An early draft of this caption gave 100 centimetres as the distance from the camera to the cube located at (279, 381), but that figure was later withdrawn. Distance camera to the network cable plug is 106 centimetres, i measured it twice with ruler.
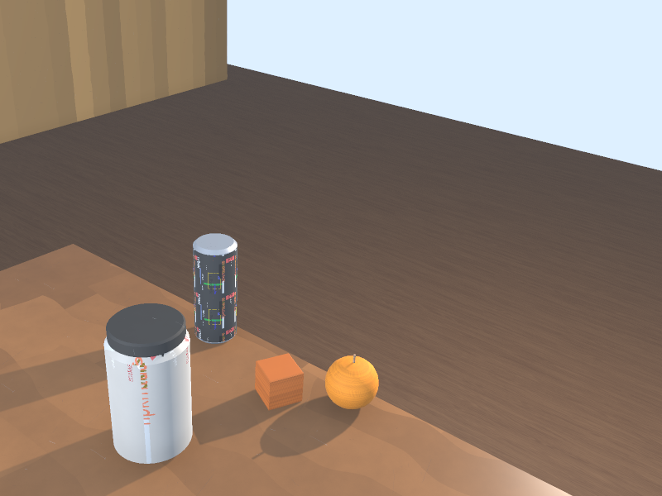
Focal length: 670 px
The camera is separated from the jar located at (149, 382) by 61 centimetres.
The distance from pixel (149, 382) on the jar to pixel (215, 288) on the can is 21 centimetres.
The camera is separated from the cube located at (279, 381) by 73 centimetres.
